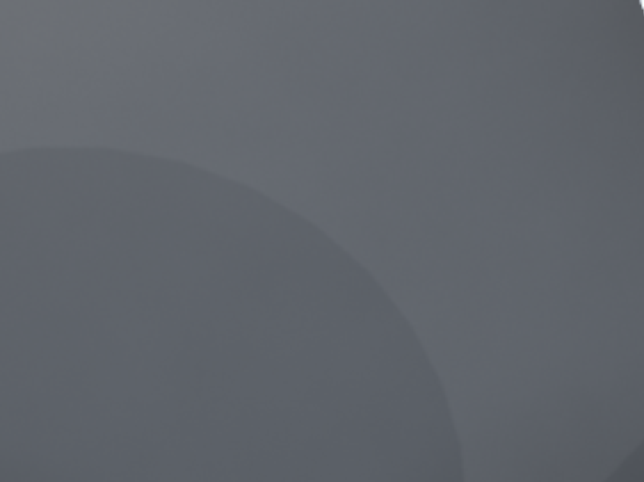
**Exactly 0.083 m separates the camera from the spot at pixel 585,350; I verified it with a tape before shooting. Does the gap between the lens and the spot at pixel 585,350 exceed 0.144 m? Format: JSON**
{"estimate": false}

